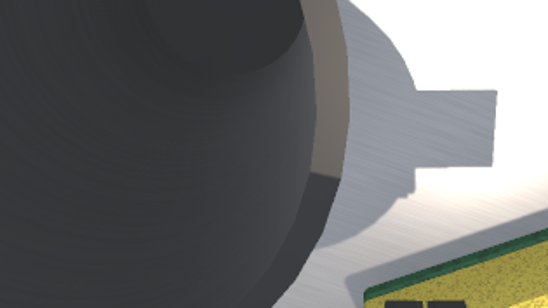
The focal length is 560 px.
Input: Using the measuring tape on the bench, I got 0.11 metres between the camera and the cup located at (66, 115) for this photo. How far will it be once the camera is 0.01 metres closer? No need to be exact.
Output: 0.1 metres
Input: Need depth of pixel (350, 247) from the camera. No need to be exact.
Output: 0.17 metres
